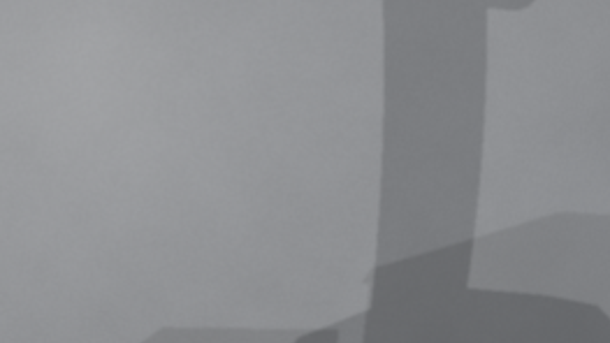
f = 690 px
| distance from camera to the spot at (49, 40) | 10.7 cm |
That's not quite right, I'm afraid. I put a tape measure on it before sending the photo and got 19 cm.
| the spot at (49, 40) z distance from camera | 19 cm |
